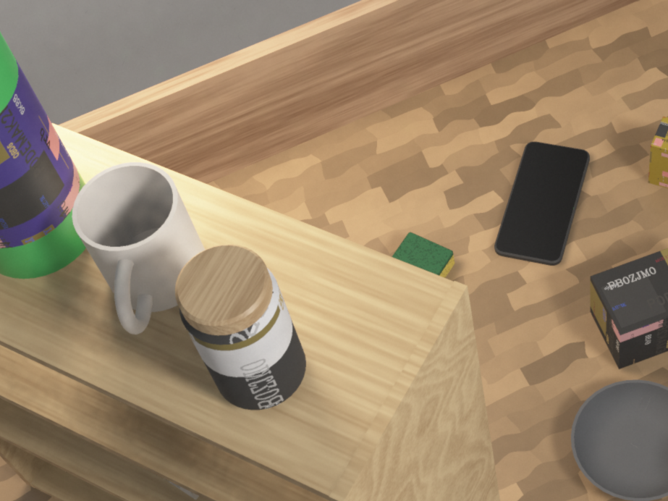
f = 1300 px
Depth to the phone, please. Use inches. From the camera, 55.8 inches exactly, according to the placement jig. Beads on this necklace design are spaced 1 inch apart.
55.8
